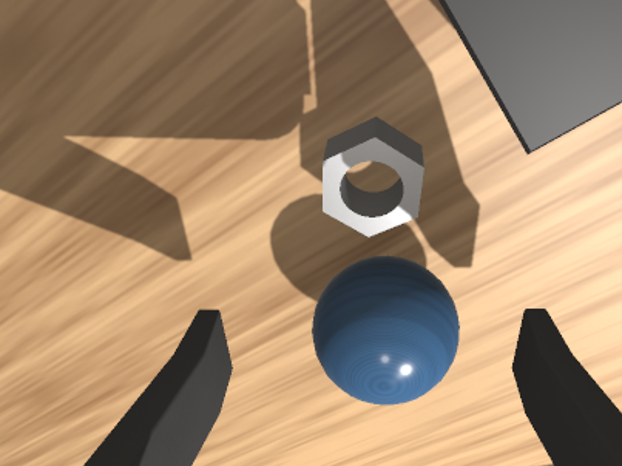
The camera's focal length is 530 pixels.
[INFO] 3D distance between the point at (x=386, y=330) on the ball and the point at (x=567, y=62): 0.08 m
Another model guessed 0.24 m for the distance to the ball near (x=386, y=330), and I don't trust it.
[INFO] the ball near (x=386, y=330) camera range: 0.13 m
